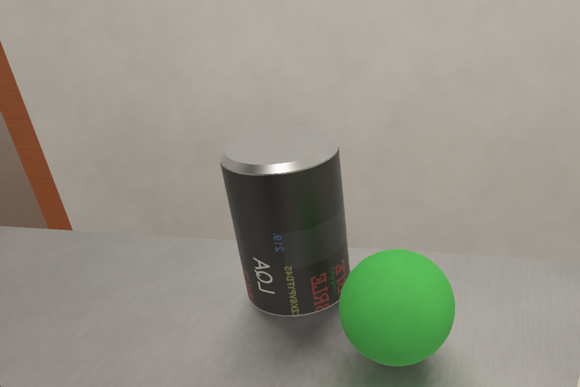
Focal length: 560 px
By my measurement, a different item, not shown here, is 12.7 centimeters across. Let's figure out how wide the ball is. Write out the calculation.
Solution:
Depth ≈ 30.7 cm
Edges: (356, 348), (438, 266)
Size in the image = √((438 − 356)² + (348 − 266)²) = 116 px
Actual size = depth × size in the image ÷ focal length = 30.7 × 116 ÷ 560 = 6.4 cm
